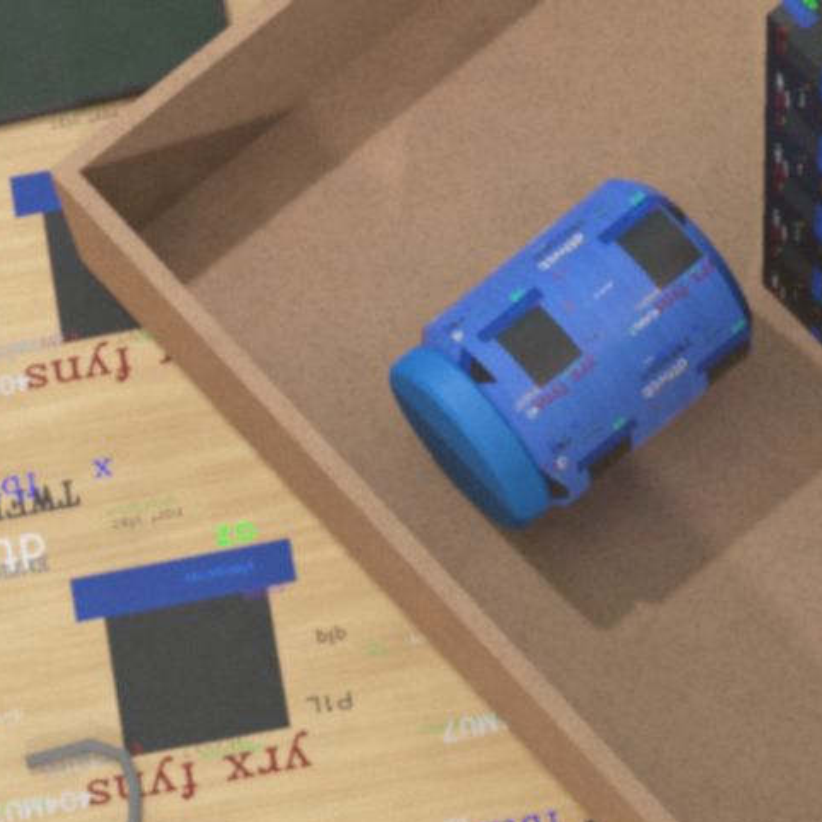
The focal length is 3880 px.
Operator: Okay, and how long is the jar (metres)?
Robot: Looks like 0.13 metres.
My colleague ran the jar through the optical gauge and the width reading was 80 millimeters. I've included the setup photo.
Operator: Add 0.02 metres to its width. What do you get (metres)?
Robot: It works out to 0.1 metres.
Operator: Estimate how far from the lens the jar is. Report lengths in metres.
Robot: It's 1.36 metres away.
